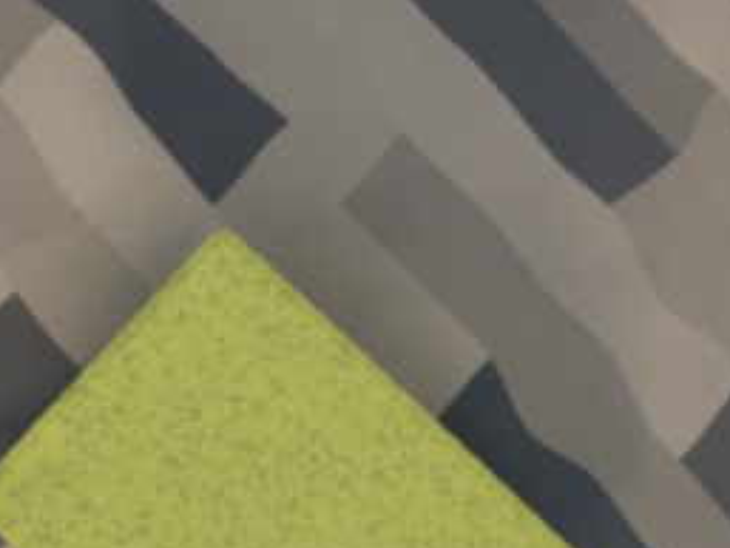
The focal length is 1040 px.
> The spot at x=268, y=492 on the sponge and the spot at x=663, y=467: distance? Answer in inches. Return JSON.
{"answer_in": 4.1}
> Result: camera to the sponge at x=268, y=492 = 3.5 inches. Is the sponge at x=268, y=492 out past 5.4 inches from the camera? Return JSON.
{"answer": false}
